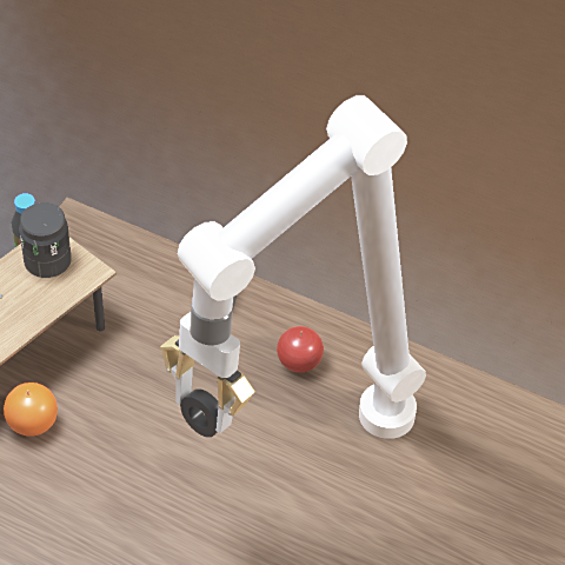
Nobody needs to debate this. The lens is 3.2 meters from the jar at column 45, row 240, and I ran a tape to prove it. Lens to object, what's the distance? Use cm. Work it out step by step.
Distance from the camera = 320.0 cm (from the question)
So the depth is 320.0 cm.
